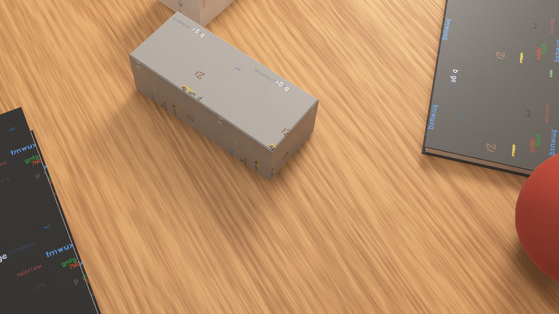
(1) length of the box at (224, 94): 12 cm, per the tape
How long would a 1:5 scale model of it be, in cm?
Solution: It works out to 2.4 centimeters.
